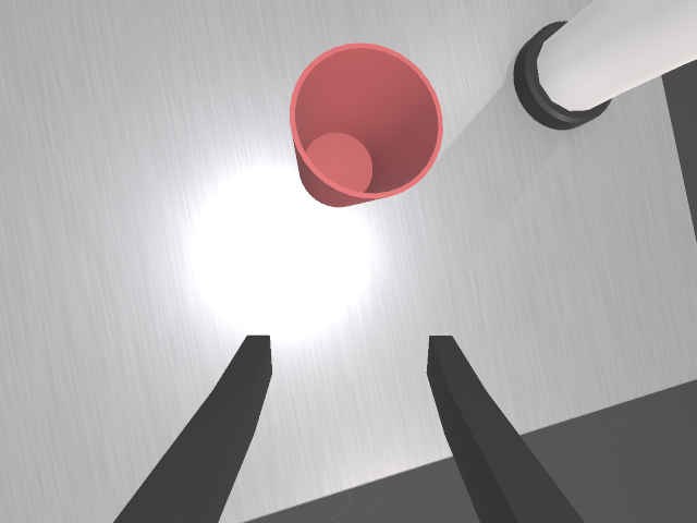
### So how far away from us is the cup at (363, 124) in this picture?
About 31.2cm.

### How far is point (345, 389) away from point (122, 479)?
roughly 16.7cm

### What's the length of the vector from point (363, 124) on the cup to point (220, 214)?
It comes to 12.6cm.

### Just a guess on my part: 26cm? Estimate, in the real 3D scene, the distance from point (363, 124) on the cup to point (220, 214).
They're about 12.6cm apart.

